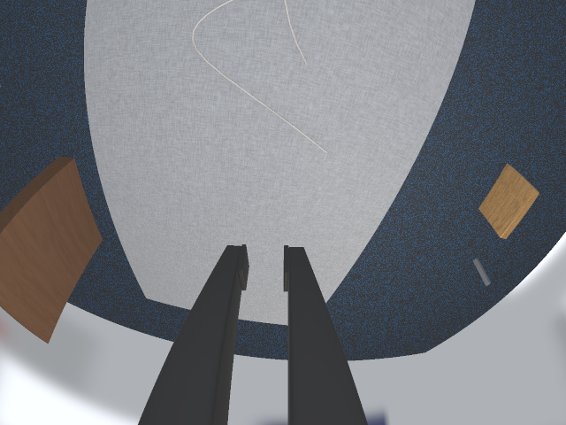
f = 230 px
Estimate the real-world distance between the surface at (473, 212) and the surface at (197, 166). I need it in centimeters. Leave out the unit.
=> 204.2
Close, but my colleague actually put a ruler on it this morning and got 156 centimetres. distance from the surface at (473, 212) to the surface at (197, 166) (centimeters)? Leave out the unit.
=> 156
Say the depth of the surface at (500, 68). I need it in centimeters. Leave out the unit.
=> 58.9
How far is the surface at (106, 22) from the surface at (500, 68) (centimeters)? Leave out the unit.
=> 135.4
